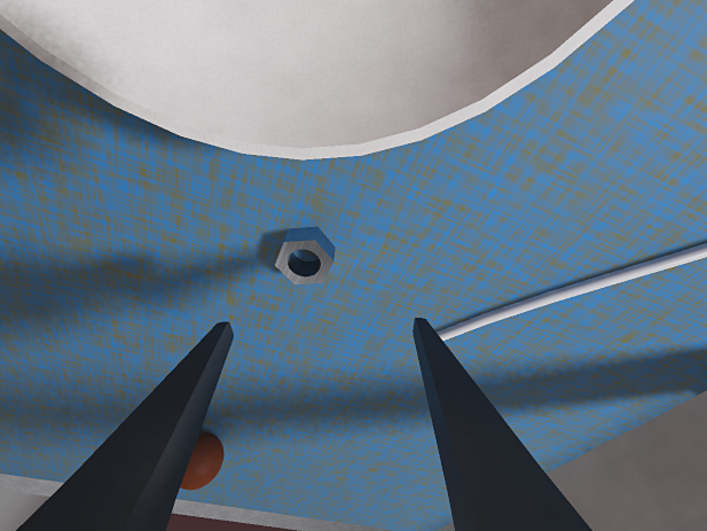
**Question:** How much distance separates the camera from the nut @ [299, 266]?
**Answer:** 15 cm

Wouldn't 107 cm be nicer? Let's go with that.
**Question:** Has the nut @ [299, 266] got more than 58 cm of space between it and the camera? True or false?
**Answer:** false

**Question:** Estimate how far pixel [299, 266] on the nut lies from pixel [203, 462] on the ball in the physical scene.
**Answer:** 21 cm

